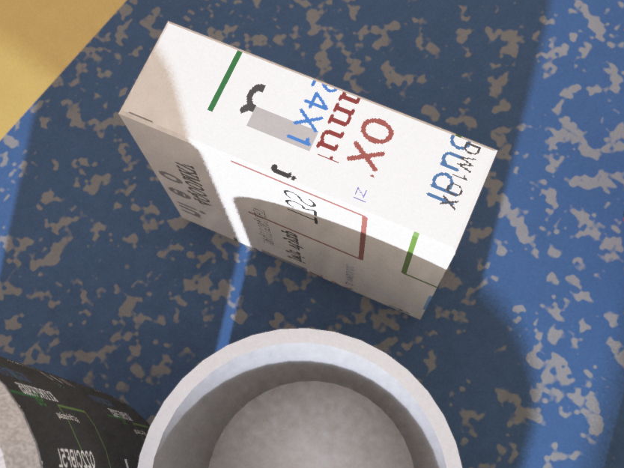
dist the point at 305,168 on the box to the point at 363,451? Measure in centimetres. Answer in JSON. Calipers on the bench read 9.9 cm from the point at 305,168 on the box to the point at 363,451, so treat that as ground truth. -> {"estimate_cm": 9.9}
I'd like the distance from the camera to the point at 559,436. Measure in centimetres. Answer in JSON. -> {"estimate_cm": 25.3}
